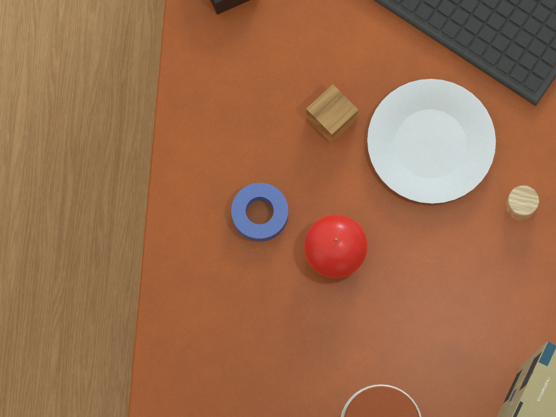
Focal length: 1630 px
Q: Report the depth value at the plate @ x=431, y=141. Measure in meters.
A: The range from the camera to the plate @ x=431, y=141 is 1.88 m.
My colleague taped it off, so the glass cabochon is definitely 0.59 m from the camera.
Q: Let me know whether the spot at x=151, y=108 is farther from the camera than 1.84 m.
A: Yes.
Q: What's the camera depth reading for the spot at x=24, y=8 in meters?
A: The spot at x=24, y=8 is at a depth of 2.63 m.
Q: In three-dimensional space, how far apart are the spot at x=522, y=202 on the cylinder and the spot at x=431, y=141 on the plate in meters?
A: The 3D distance between the spot at x=522, y=202 on the cylinder and the spot at x=431, y=141 on the plate comes to 0.13 m.
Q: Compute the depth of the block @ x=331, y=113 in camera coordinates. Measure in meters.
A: Relative to the camera, the block @ x=331, y=113 sits at a depth of 1.85 m.
